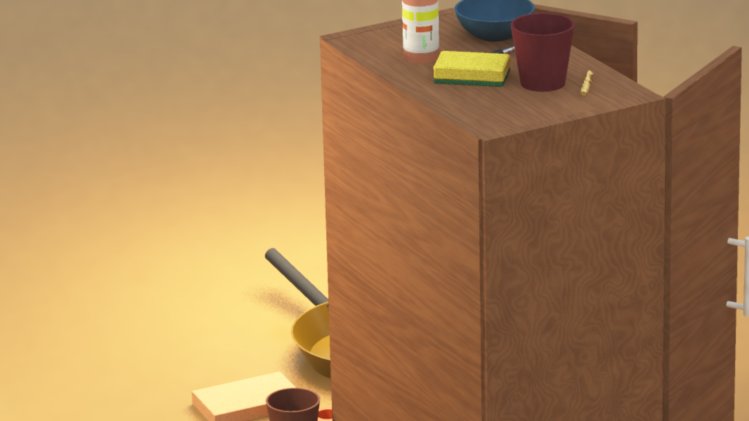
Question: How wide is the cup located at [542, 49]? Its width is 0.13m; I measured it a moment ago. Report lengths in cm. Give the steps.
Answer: Real size = 13.0 cm (from the question)
There's nothing to calculate: the width is 13.0 cm.
